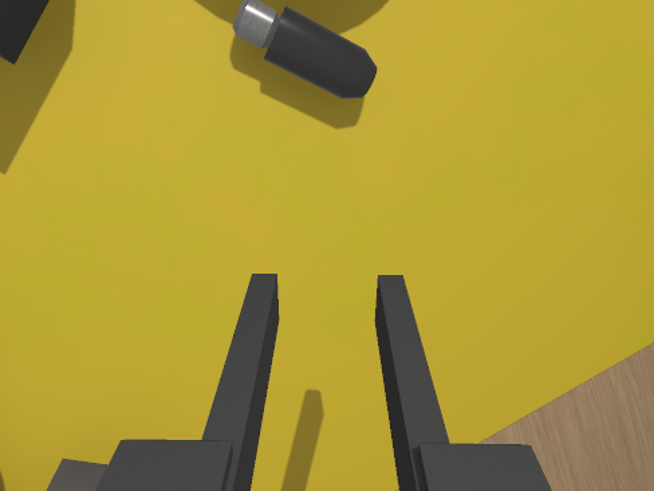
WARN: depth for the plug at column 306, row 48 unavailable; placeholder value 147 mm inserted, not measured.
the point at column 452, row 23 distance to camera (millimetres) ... 192
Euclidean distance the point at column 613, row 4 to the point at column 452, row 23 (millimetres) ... 87
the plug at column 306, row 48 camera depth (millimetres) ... 157
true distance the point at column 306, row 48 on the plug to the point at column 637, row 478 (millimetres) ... 1838
